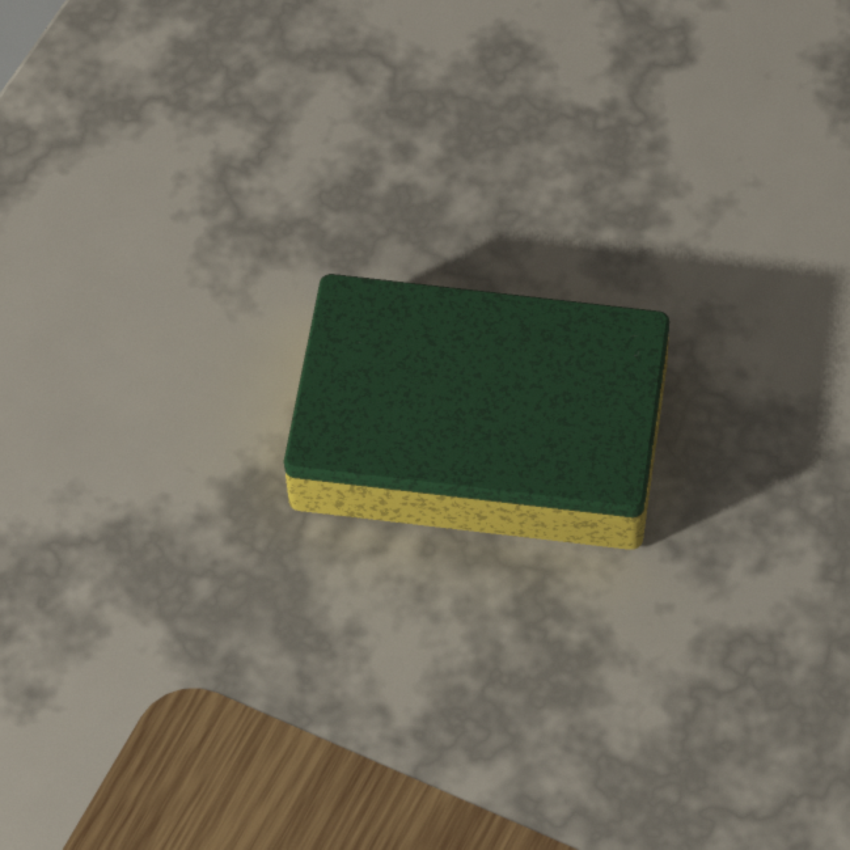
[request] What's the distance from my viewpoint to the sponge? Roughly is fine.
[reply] 96 cm
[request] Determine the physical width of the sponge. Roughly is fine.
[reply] 7 cm
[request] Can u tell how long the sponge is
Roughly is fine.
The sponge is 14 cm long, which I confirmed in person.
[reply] 14 cm
